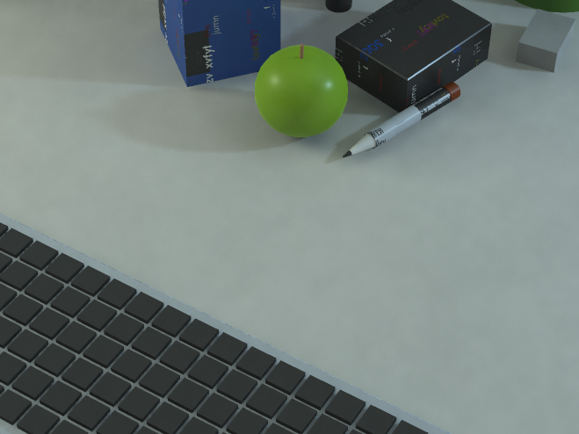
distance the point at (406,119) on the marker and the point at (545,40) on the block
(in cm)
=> 12.4 cm
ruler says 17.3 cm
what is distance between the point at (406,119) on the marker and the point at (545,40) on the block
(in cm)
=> 17.3 cm
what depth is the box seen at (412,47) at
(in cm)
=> 134.7 cm
